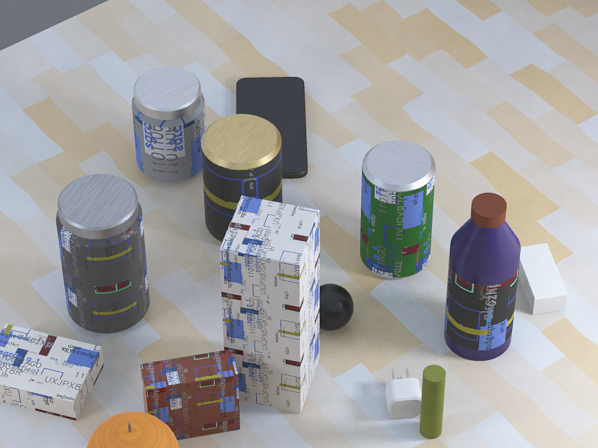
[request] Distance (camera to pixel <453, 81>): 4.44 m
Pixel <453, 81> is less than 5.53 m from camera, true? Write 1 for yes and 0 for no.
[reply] 1
